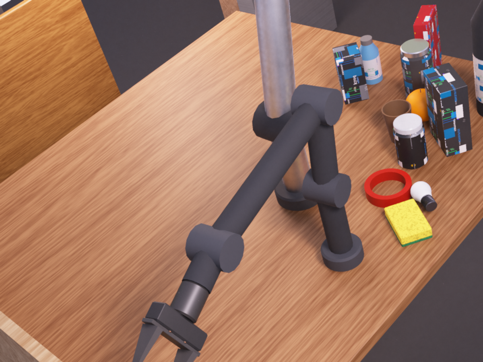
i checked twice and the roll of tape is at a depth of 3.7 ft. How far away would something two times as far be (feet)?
7.4 ft
